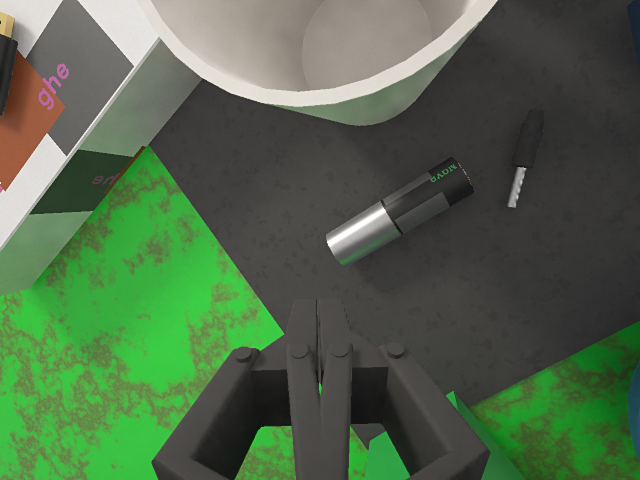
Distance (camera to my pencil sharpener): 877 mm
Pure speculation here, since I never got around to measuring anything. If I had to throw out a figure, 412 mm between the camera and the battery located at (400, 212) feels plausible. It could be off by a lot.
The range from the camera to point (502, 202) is 155 mm.
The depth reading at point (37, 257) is 204 mm.
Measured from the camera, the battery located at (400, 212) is 148 mm away.
